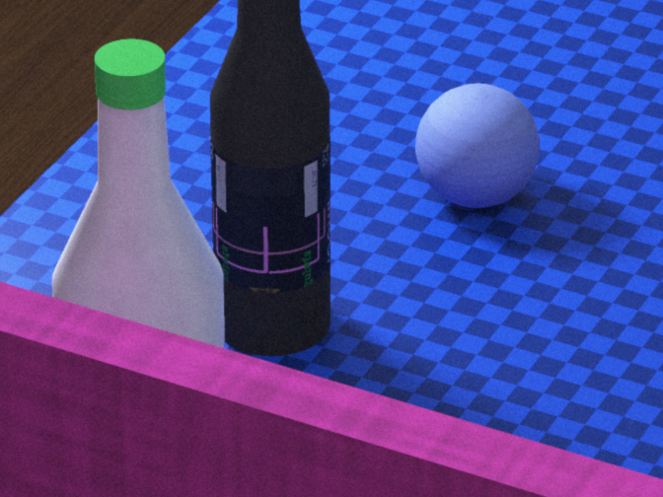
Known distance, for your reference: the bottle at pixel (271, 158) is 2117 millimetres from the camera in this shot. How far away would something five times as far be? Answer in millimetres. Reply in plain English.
That comes to 10585 millimetres.
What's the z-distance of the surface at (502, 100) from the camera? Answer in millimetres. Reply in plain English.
The depth is 2283 millimetres.
